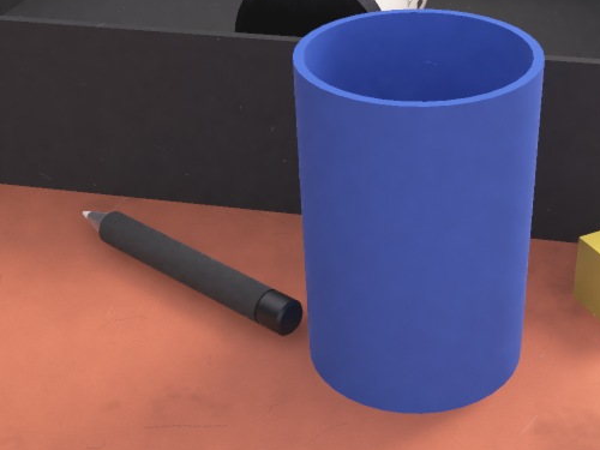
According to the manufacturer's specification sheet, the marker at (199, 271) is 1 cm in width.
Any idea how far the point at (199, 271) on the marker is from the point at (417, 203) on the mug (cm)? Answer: ~9.4 cm
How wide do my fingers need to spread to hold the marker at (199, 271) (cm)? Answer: 1 cm
